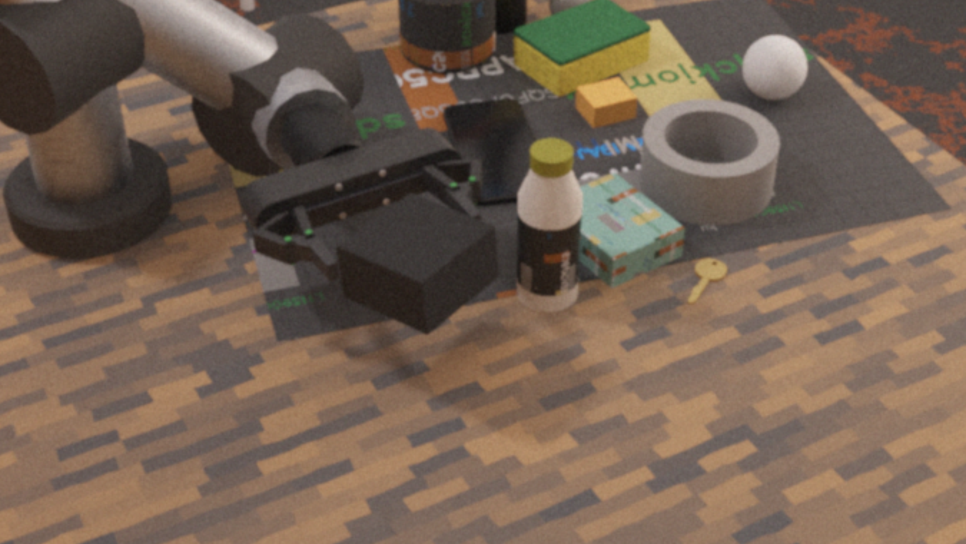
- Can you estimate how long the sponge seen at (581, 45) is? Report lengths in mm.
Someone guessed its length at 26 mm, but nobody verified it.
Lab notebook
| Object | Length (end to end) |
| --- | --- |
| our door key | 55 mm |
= 121
